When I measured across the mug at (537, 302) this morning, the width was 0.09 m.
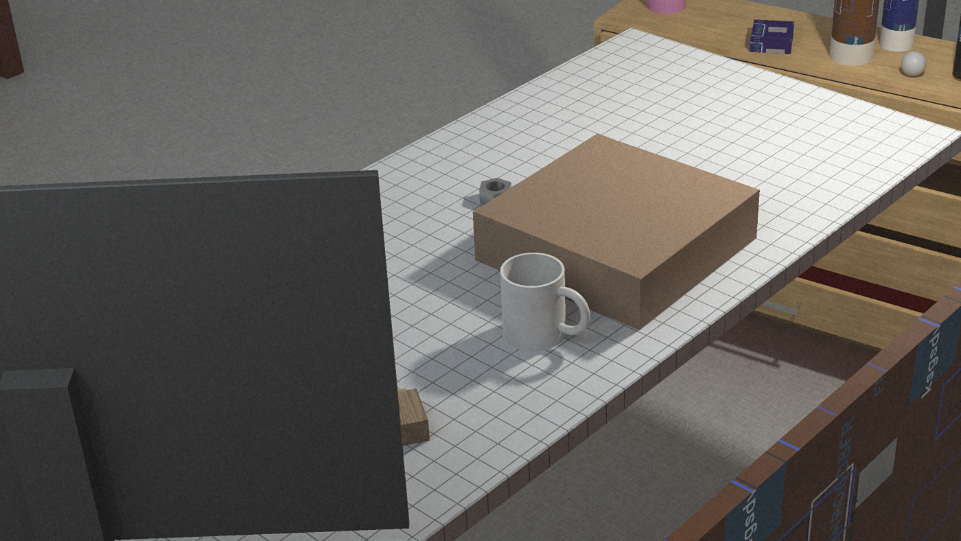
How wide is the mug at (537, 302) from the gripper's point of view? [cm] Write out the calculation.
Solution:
Actual span = 9.0 cm, as given
There's nothing to calculate: the width is 9.0 cm.
